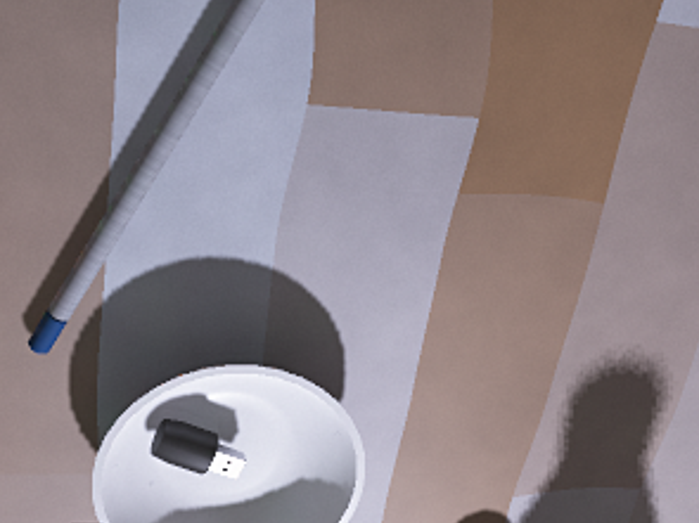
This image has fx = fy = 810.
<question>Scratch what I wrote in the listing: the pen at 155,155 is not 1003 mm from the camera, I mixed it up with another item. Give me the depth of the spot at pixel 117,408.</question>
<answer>It's 281 mm away.</answer>
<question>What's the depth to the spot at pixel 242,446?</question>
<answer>Roughly 294 mm from the viewpoint.</answer>
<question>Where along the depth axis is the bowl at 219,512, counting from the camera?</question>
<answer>That's 303 mm.</answer>
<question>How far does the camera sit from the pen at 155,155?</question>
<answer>Roughly 242 mm from the viewpoint.</answer>
